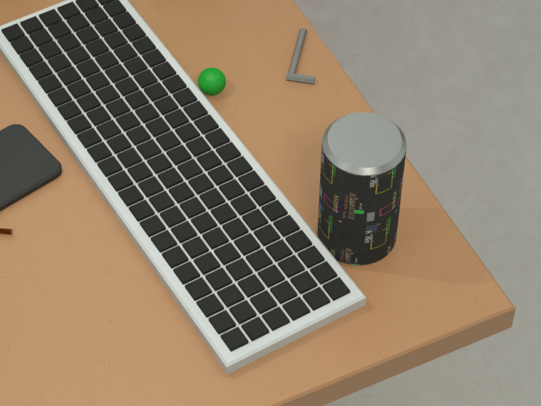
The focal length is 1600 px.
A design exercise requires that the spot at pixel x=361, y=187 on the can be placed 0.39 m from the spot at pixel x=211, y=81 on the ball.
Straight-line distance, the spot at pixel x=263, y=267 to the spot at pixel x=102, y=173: 0.17 m.
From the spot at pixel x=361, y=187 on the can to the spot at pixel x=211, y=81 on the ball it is 0.24 m.
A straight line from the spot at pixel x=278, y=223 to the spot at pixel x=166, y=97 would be 0.17 m long.
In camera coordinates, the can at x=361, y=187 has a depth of 1.24 m.
